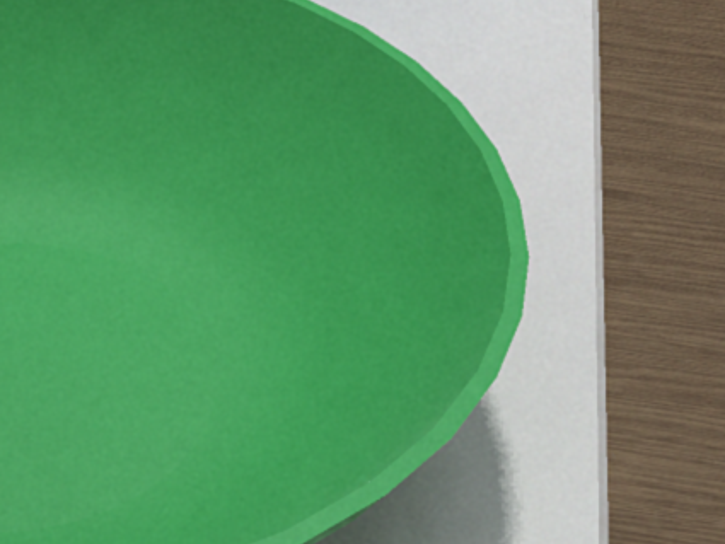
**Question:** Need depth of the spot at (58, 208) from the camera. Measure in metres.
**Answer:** 0.322 m.

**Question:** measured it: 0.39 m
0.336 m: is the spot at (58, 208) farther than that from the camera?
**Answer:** Yes.

